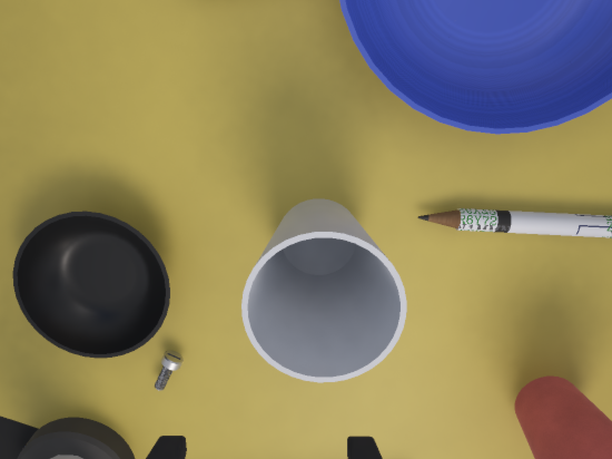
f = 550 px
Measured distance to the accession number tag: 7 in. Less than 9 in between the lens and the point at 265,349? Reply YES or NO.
NO

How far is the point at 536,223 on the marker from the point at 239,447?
11 in

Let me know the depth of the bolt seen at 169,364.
15 in

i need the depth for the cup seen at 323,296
14 in

